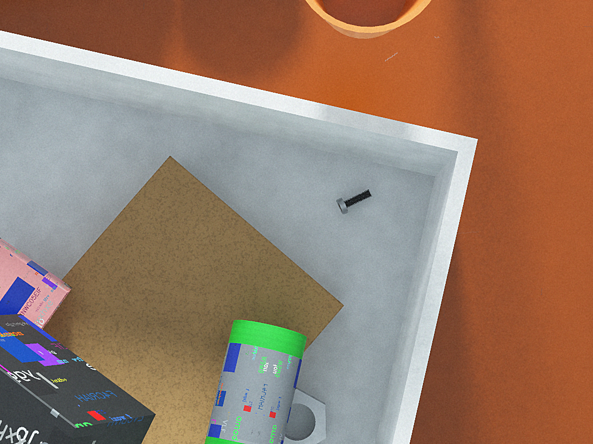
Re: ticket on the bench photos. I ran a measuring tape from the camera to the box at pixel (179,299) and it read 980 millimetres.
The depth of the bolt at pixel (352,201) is 1018 millimetres.
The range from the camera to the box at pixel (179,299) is 980 millimetres.
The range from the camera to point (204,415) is 976 millimetres.
